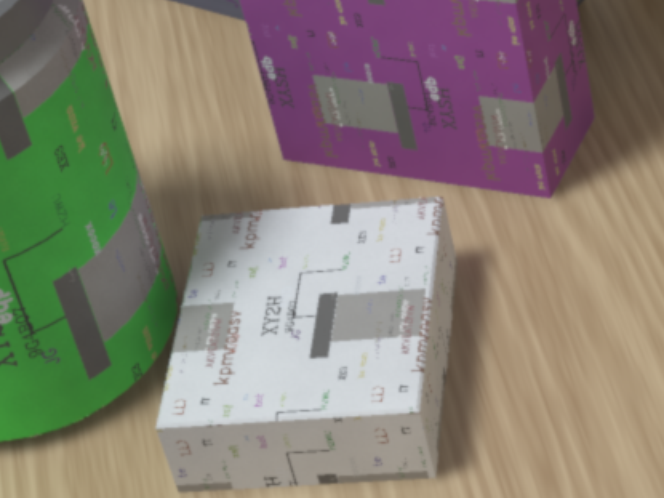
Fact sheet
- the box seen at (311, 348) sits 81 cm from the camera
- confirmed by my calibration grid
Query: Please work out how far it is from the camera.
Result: 81 cm
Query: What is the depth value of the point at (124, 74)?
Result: 100.1 cm
